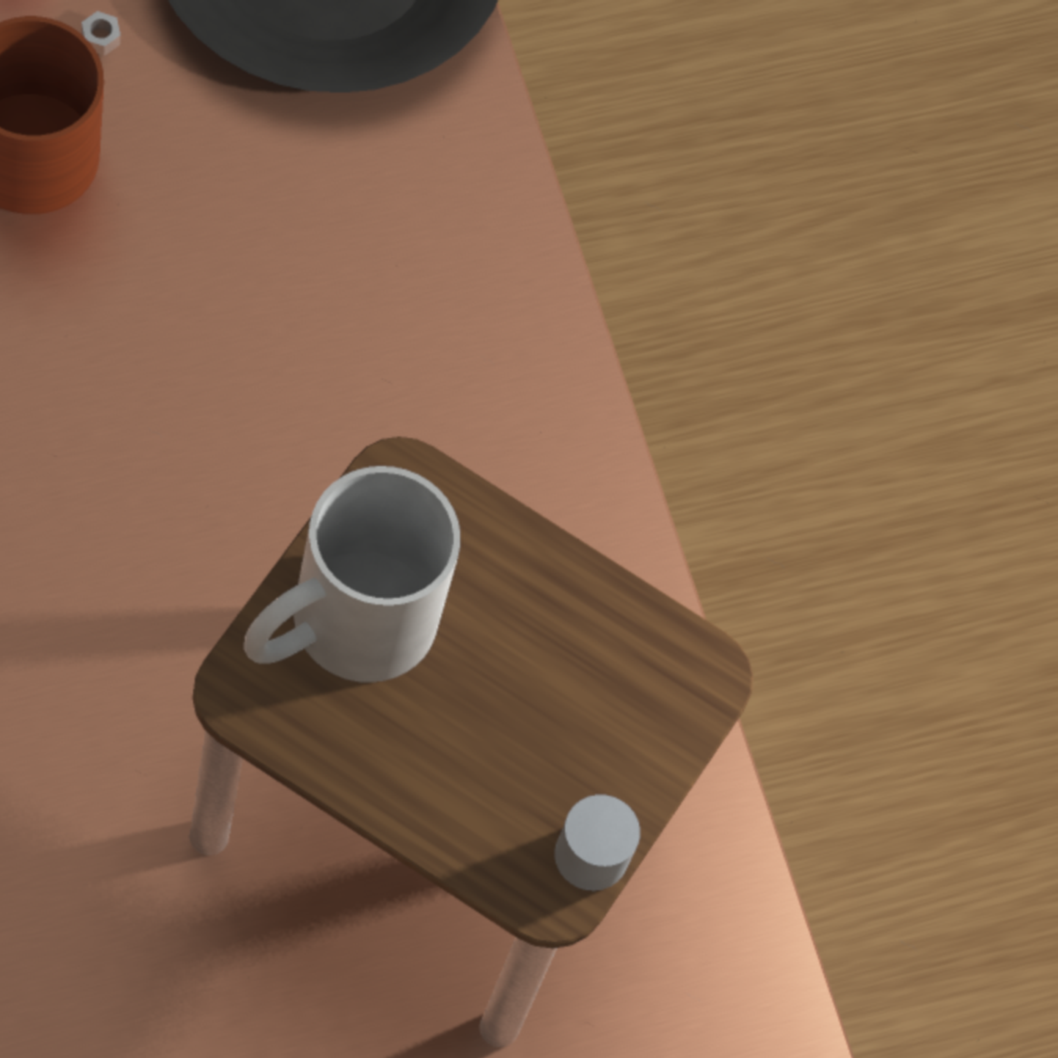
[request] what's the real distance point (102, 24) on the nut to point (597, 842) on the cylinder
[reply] Around 0.62 m.
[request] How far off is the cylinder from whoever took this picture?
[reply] Around 1.73 m.
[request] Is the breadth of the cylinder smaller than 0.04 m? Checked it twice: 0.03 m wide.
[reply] Yes.
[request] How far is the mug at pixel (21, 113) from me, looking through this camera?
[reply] Around 1.96 m.
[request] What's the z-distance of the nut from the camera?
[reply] Around 1.98 m.
